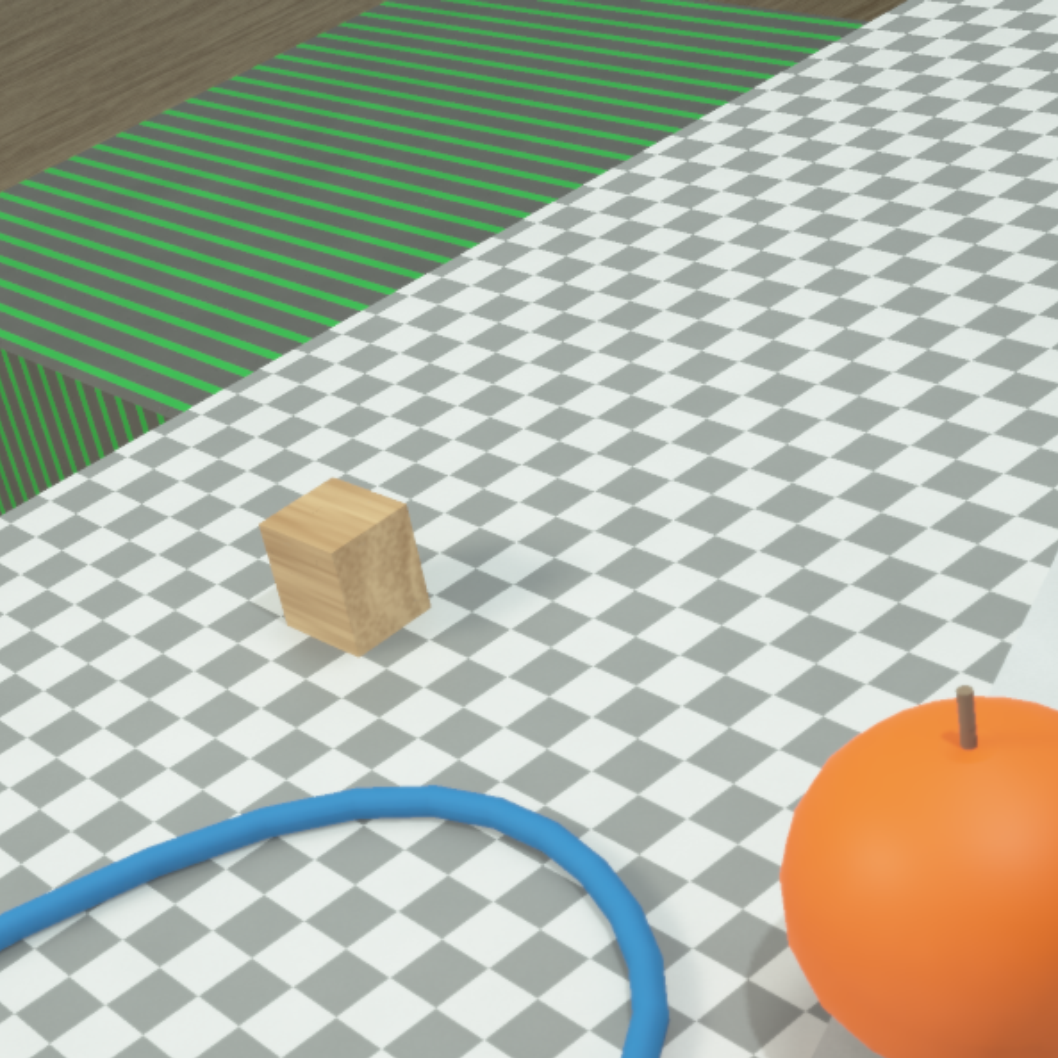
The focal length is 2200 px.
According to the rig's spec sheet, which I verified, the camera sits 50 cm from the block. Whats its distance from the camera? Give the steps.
Depth = 50.0 cm (your figure)
There's nothing to calculate: the depth is 50.0 cm.
